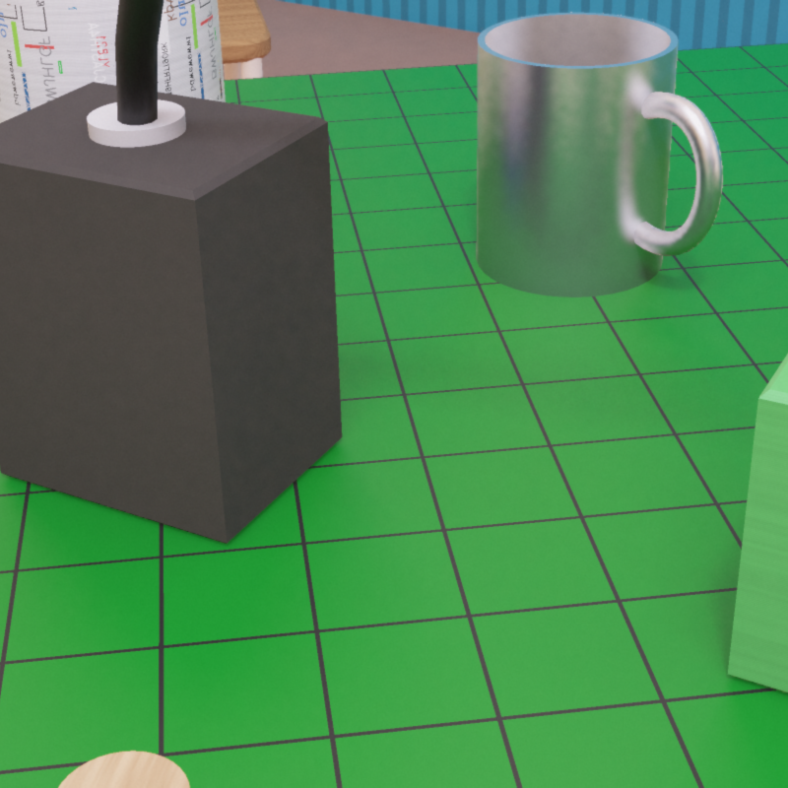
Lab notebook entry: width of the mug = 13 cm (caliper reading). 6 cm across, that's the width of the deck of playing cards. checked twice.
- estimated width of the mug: 13 cm
